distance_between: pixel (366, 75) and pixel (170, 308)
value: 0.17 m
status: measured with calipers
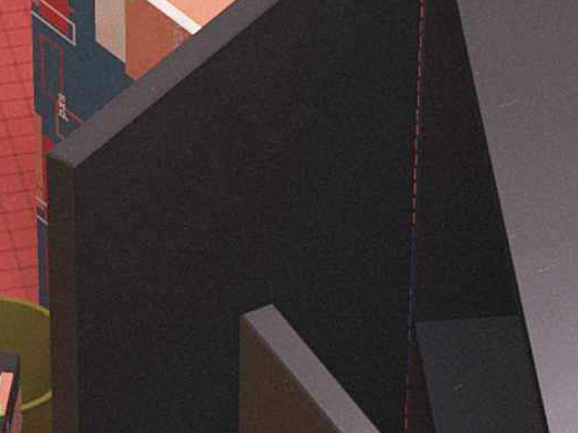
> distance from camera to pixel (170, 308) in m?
Roughly 2.64 m.
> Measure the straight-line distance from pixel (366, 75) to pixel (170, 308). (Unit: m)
0.17 m.
